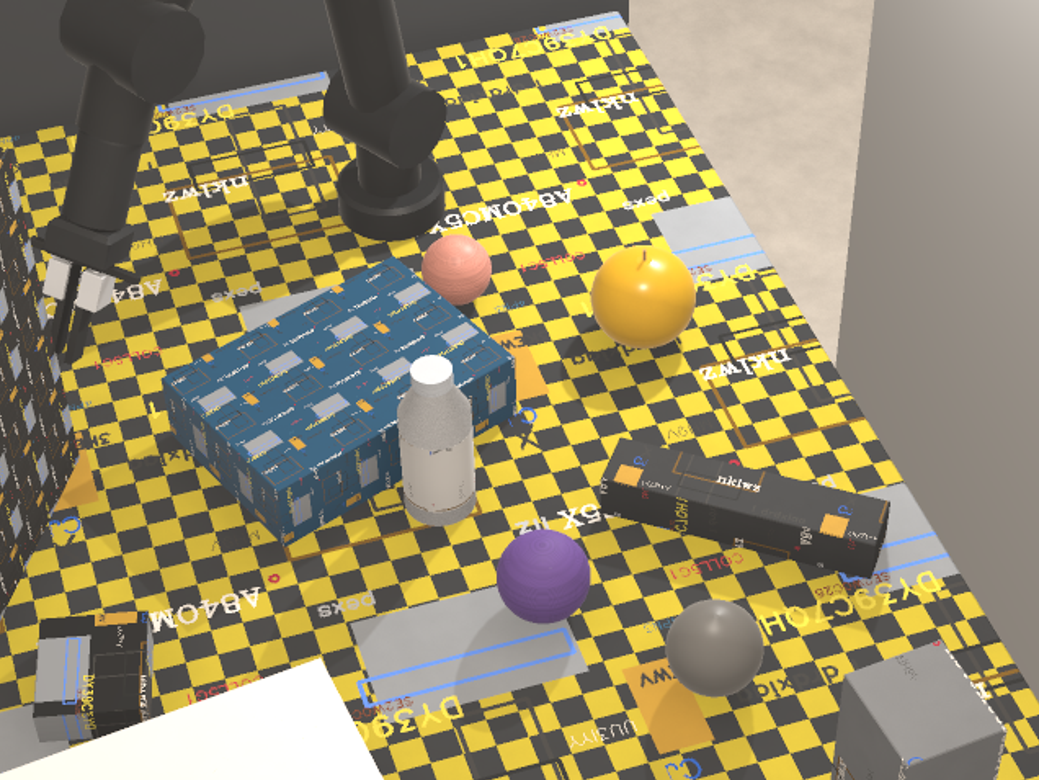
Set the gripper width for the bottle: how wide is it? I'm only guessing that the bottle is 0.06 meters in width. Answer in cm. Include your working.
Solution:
Depth ≈ 163.7 cm
Endpoints: (400, 443), (472, 438)
Span in the image = √((472 - 400)² + (443 - 438)²) = 72 px
Focal length ≈ 2280 px
Actual span = depth · span in the image / focal length = 163.7 · 72 / 2280 = 5.2 cm
